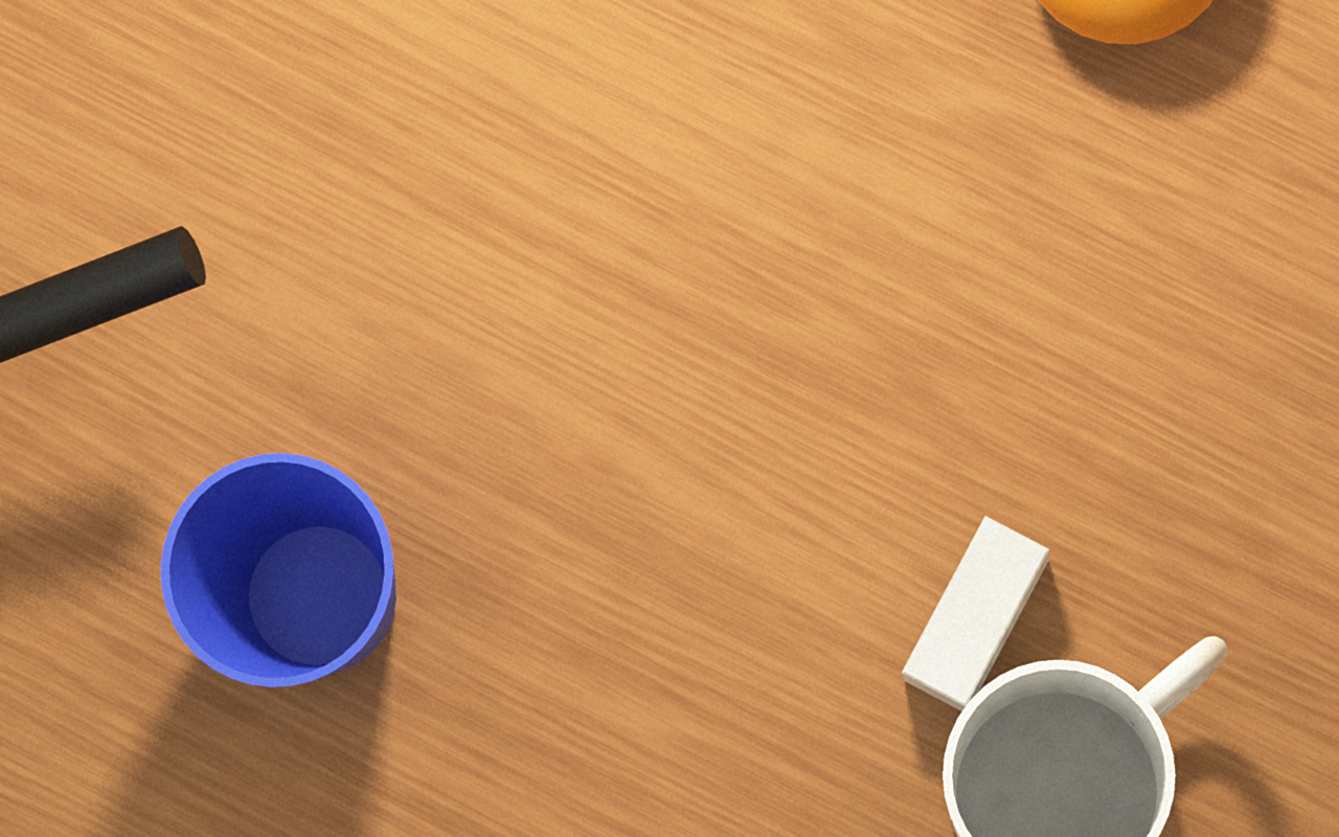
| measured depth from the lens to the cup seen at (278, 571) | 1.7 m |
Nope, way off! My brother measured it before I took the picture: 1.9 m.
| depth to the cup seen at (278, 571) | 1.9 m |
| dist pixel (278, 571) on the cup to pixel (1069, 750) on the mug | 0.3 m |
